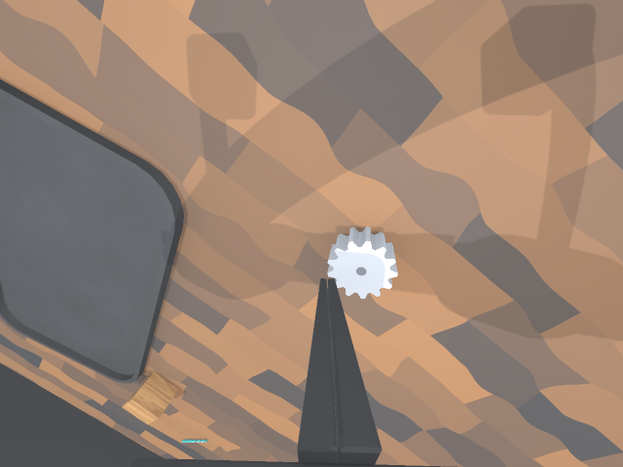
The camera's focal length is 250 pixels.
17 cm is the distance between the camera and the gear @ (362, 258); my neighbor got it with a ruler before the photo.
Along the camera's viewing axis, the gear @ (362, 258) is 17 cm out.
